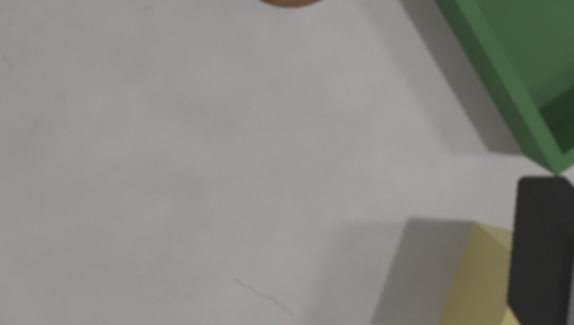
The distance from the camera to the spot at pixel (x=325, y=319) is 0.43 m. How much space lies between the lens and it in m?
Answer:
0.43 m
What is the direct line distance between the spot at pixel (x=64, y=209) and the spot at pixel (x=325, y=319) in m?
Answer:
0.123 m
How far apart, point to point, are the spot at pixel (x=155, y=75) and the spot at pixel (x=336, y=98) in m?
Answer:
0.076 m
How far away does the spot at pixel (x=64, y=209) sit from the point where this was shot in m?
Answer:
0.393 m
